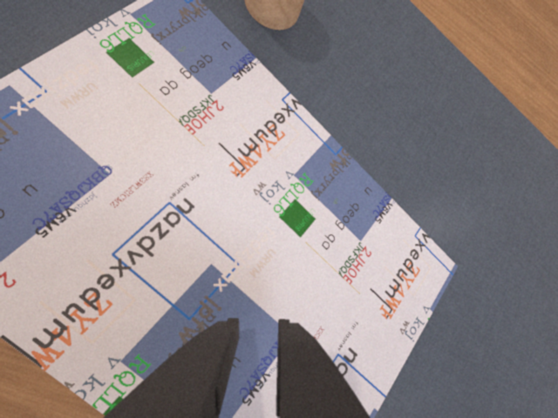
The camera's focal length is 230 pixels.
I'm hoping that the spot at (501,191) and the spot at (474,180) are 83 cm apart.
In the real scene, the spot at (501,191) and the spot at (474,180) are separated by 3 cm, point to point.
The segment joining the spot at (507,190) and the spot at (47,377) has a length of 36 cm.
